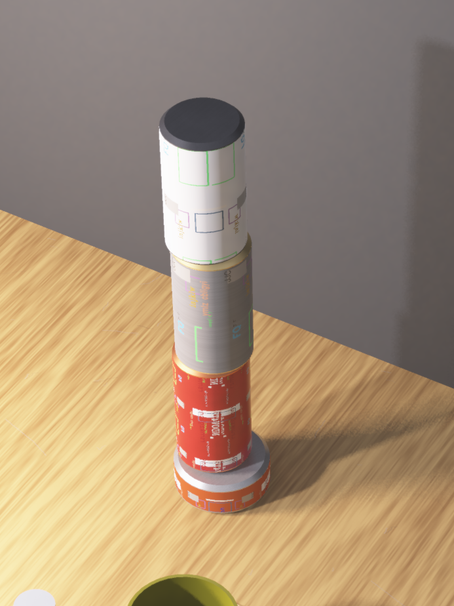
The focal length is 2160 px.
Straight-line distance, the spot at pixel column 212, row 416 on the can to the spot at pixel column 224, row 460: 0.05 m.
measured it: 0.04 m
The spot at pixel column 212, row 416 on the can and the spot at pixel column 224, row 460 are 0.04 m apart.
